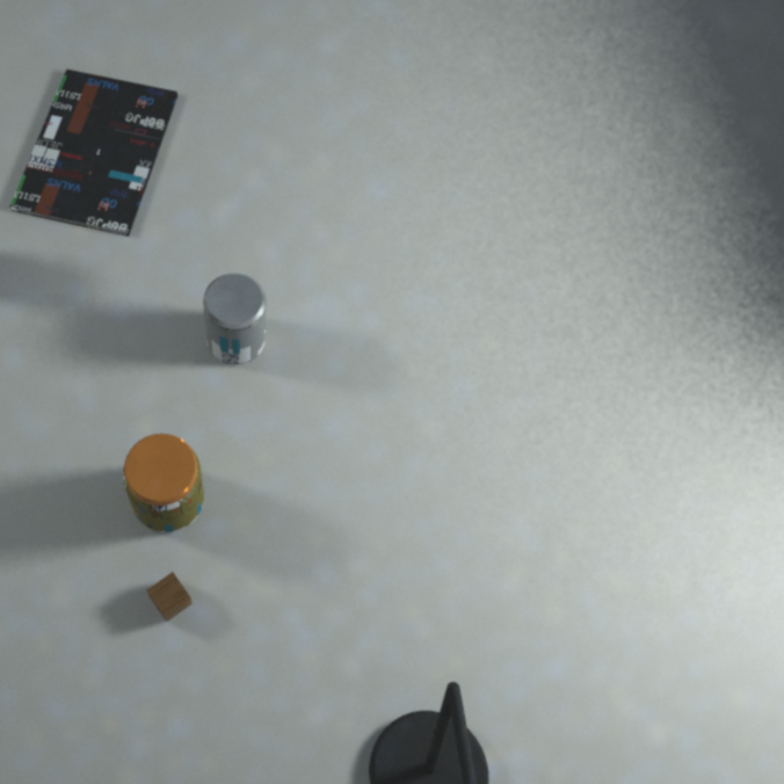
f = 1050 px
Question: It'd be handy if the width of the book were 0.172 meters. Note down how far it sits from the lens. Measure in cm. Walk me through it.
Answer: Physical span ≈ 16.6 cm
Opposite edges: (40, 132), (151, 171)
Span in pixels = sqrt((151 - 40)^2 + (171 - 132)^2) = 118 px
Distance from the camera = focal length * physical span / span in pixels = 1050 * 16.6 / 118 = 147.7 cm
